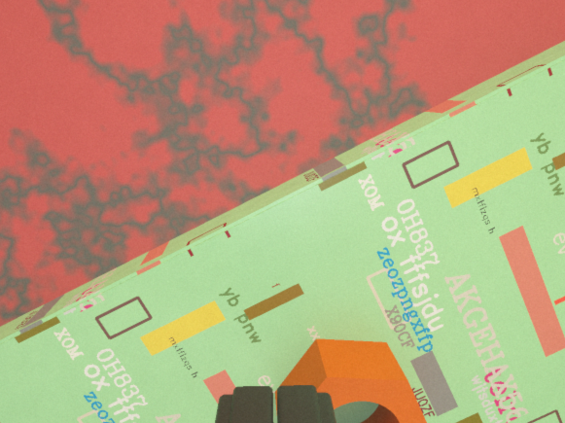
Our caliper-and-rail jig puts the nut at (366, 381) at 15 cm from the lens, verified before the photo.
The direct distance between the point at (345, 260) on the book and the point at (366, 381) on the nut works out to 4.1 cm.
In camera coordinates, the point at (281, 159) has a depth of 17.9 cm.
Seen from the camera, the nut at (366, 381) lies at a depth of 15 cm.
